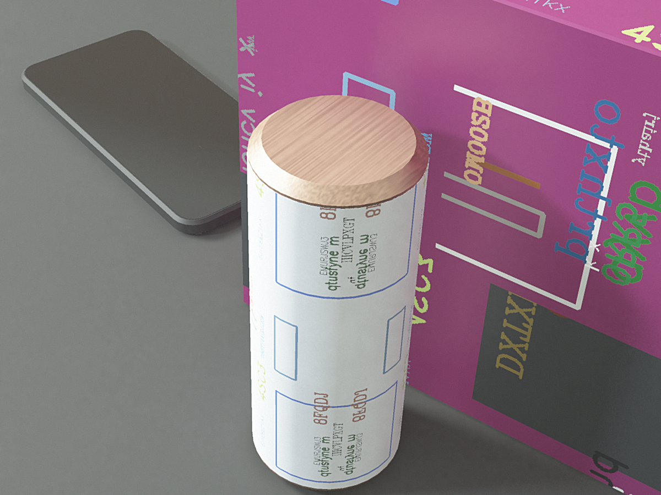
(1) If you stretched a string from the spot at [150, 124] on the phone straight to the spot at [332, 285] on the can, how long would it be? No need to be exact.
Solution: ~24 centimeters.
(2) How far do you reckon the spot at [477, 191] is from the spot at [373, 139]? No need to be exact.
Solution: ~5 centimeters.
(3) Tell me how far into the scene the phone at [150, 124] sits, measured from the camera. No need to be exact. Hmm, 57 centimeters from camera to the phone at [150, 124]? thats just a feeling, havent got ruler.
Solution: ~56 centimeters.
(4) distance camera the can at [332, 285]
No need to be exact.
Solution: ~35 centimeters.
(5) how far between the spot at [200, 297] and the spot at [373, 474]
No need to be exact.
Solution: ~12 centimeters.
